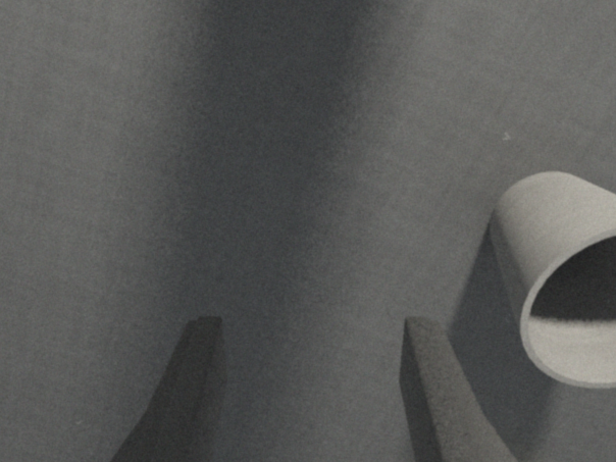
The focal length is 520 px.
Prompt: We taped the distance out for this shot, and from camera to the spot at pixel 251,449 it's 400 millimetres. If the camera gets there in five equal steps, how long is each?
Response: 80 millimetres

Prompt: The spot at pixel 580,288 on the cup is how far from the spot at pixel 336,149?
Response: 157 millimetres

